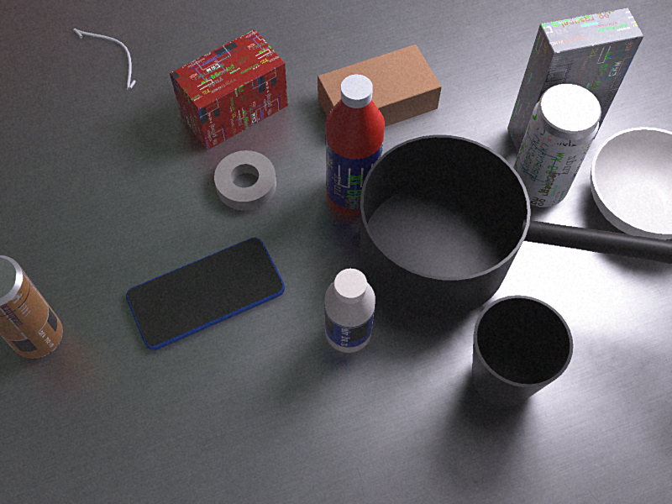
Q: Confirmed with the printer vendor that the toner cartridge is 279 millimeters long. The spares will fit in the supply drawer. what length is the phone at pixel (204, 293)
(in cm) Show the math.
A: Depth ~ 86.8 cm
Edges: (135, 322), (273, 263)
Apparent span = sqrt((273 - 135)**2 + (322 - 263)**2) = 150 px
Focal length ~ 820 px
Real span = depth * apparent span / focal length = 86.8 * 150 / 820 = 15.9 cm
